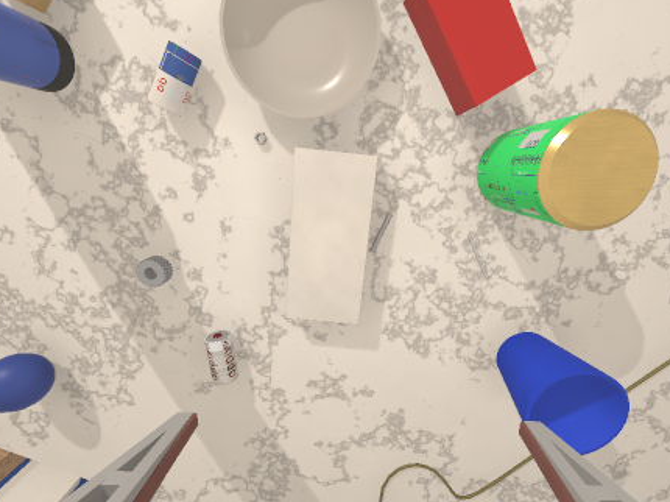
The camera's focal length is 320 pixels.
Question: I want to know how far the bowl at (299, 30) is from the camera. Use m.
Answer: 0.271 meters

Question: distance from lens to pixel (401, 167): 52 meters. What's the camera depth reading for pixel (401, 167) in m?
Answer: About 0.297 meters, going by the photo. Is 52 meters a typo?

